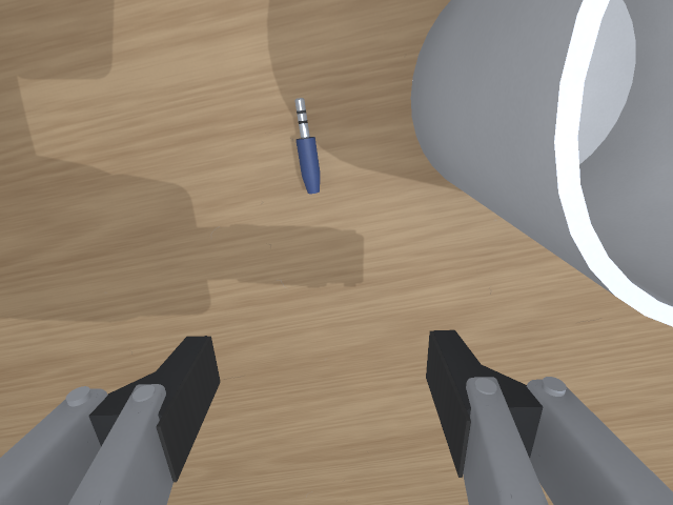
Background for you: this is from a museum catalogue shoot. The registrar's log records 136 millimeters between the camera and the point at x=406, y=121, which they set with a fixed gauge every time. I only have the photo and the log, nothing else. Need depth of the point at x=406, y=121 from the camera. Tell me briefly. It's 136 millimeters away.
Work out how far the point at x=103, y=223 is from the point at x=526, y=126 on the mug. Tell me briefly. I get 165 millimeters.
